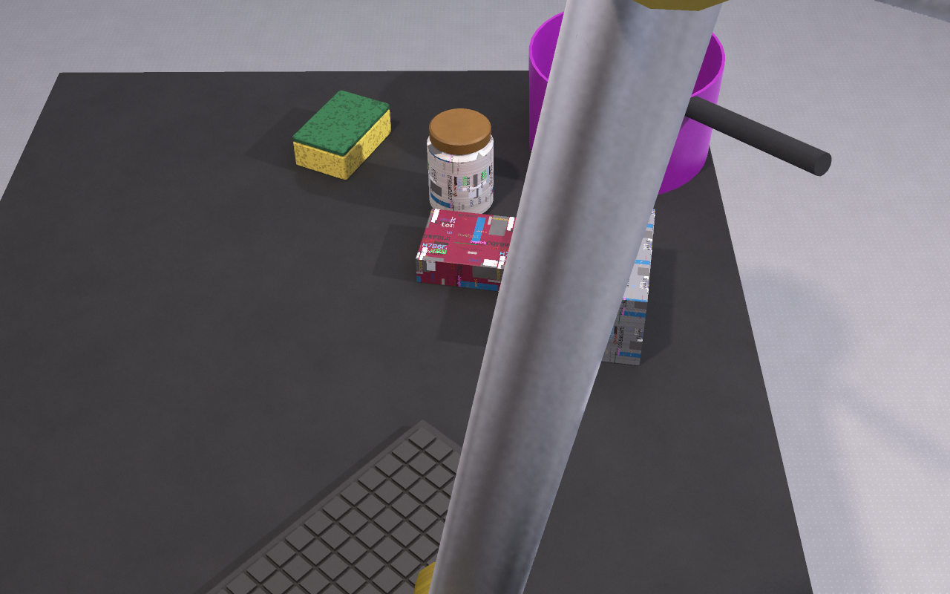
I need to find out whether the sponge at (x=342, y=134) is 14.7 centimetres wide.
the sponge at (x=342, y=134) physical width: 7.3 centimetres
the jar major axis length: 10.1 centimetres
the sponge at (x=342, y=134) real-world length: 10.6 centimetres
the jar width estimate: 6.4 centimetres
